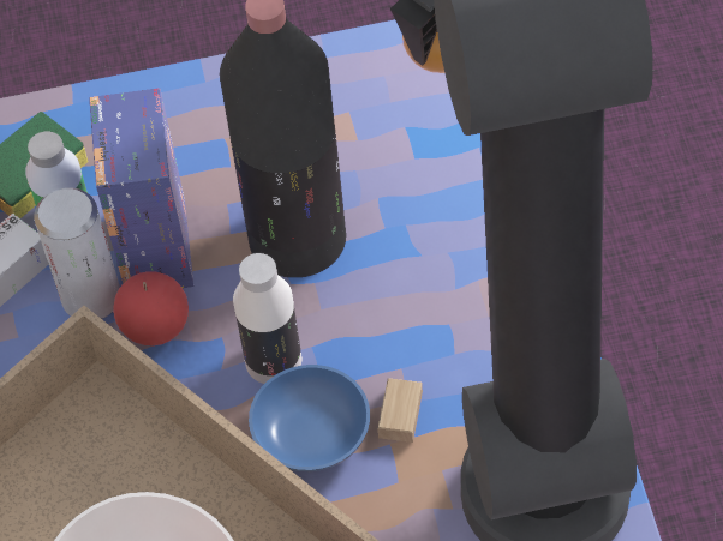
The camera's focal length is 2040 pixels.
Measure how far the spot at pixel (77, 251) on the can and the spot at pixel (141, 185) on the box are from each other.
They're about 0.08 meters apart.
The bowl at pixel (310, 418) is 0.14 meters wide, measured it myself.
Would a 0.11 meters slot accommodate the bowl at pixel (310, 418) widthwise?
No.
